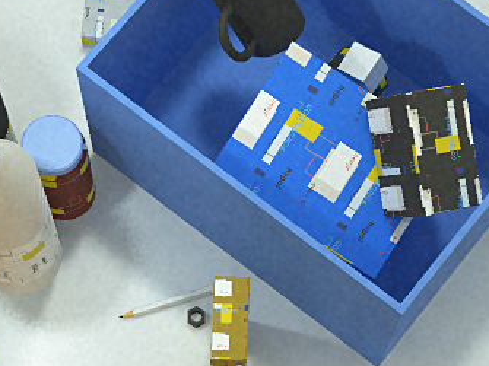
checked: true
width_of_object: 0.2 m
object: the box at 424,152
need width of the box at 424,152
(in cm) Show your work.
Real size = 20.0 cm (given)
There's nothing to calculate: the width is 20.0 cm.
